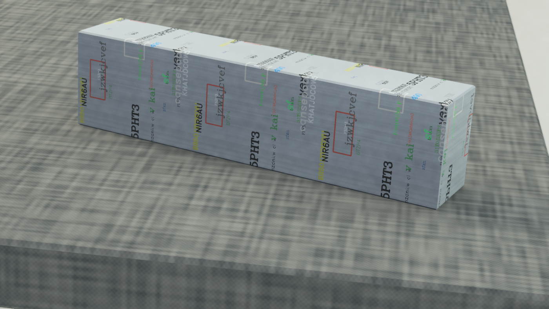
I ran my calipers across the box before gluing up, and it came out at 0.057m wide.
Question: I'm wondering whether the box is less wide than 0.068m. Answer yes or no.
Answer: yes

